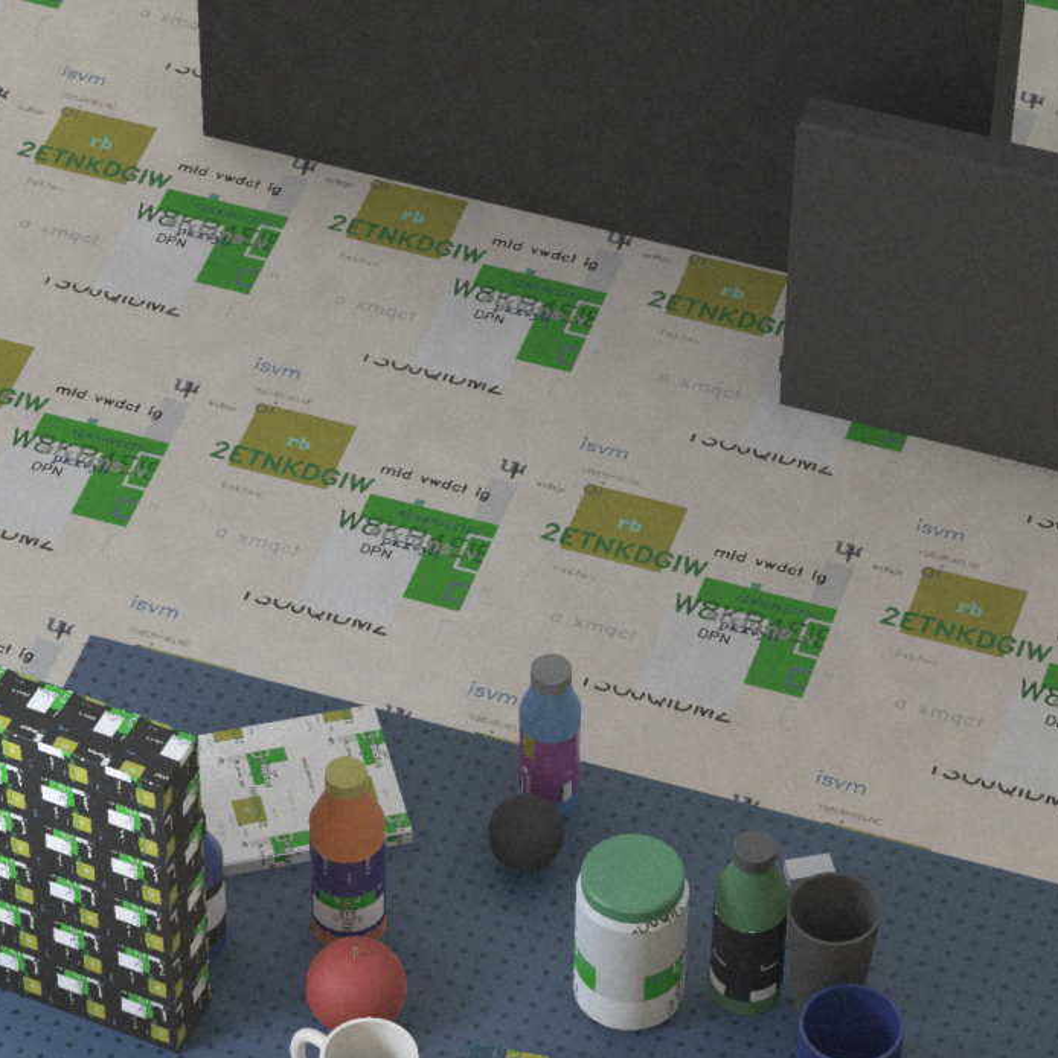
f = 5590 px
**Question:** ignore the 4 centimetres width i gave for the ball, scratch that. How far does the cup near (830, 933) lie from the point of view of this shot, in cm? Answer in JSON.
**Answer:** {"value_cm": 400}

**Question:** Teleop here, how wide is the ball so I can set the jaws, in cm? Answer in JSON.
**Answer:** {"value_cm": 6}

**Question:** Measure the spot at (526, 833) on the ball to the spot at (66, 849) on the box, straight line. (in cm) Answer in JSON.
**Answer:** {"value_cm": 37}

